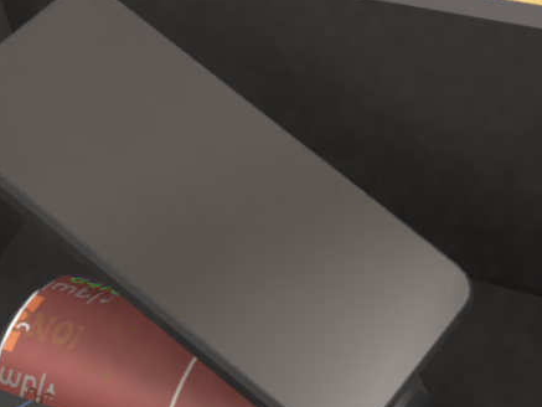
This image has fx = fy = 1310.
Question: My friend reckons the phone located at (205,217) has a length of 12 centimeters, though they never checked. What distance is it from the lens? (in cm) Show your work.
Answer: Actual size ≈ 14.7 cm
Edge pixels: (1, 43), (412, 382)
Size in pixels = √((412 - 1)² + (382 - 43)²) = 533 px
Distance = focal length × actual size / size in pixels = 1310 × 14.7 / 533 = 36.1 cm
